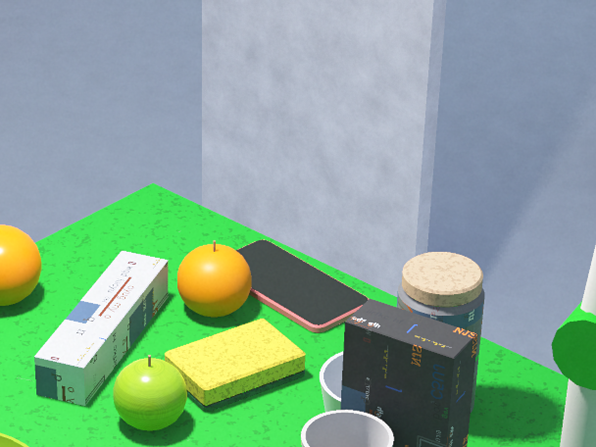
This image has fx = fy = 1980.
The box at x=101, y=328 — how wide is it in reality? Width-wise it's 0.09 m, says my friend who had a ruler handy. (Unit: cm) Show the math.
Physical size ≈ 9.0 cm, as given
There's nothing to calculate: the width is 9.0 cm.
